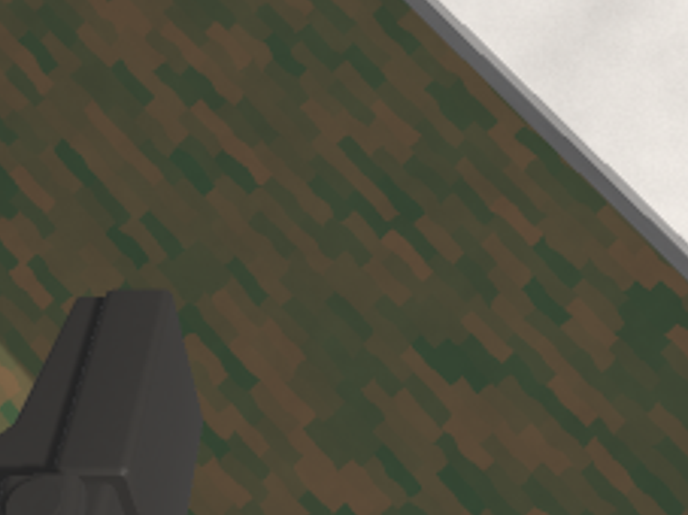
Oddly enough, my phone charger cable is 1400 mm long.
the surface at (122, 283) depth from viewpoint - 1112 mm
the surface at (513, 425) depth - 1032 mm
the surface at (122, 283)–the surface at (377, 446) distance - 341 mm
